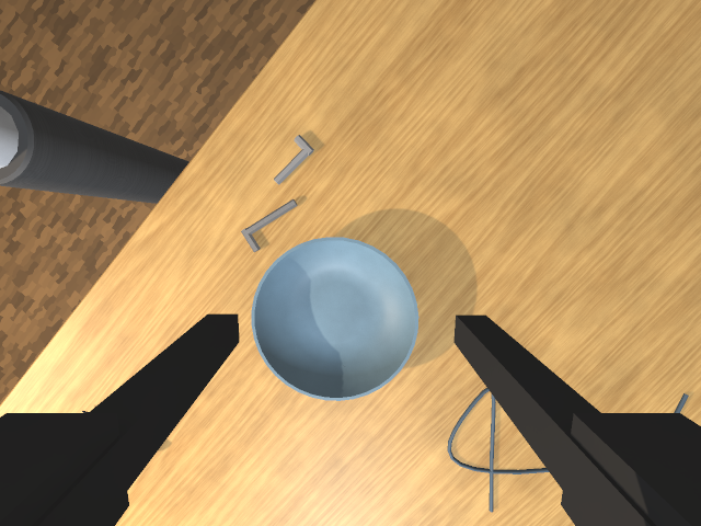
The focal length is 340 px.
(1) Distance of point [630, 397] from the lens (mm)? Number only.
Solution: 349
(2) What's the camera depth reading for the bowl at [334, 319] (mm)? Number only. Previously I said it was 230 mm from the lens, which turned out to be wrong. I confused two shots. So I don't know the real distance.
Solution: 346
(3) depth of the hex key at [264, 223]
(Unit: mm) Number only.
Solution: 335
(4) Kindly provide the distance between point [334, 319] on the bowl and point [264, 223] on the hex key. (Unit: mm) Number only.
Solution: 118
